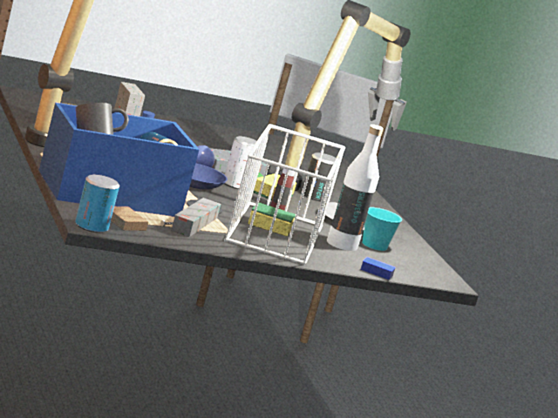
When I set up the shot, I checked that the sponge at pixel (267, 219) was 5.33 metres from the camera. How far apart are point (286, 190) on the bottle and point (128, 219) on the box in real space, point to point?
around 0.75 metres
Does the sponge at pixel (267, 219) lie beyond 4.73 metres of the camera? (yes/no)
yes
